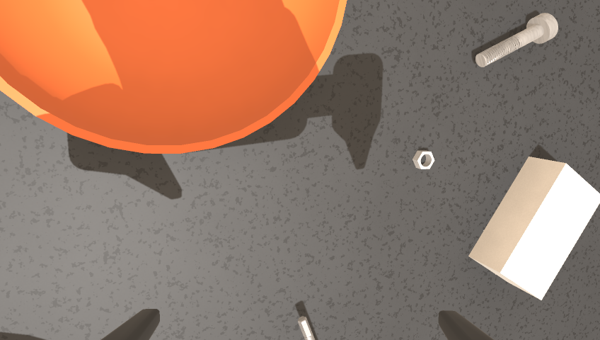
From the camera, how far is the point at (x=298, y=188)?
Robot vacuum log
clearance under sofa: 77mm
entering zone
217mm.
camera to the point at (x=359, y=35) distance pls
213mm.
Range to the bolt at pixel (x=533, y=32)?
233mm.
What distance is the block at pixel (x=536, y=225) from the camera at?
240mm.
